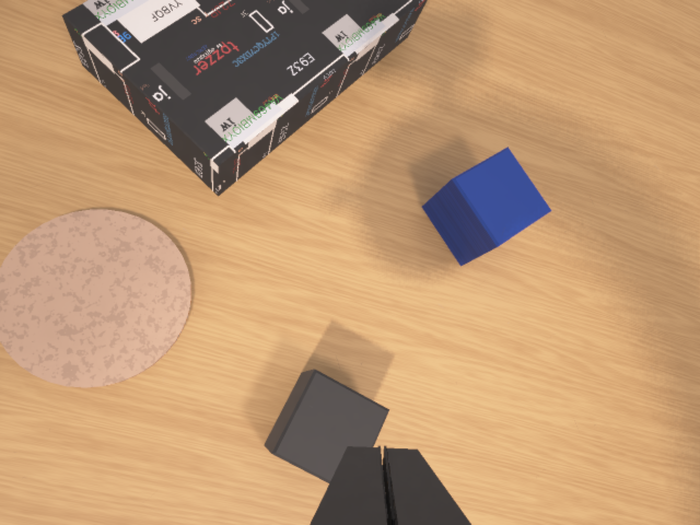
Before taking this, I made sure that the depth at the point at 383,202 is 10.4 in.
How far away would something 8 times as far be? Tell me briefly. That would be 83.2 in.
